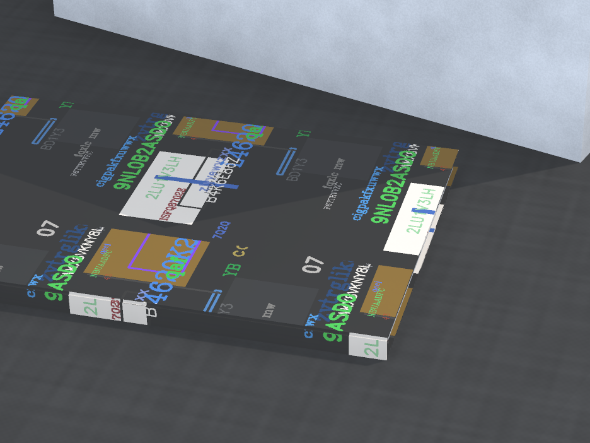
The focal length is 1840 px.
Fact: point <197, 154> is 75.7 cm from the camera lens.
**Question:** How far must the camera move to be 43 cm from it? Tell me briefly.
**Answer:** That comes to 32.7 cm.

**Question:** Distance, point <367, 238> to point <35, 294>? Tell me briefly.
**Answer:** 12.7 cm

